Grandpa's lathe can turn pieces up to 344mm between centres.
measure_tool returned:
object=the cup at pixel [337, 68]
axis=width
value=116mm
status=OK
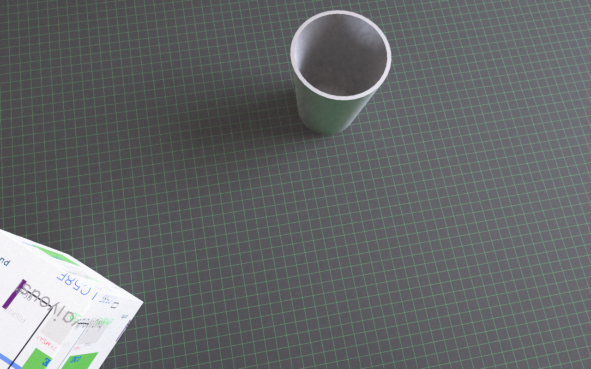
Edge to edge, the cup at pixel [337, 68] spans 116mm.
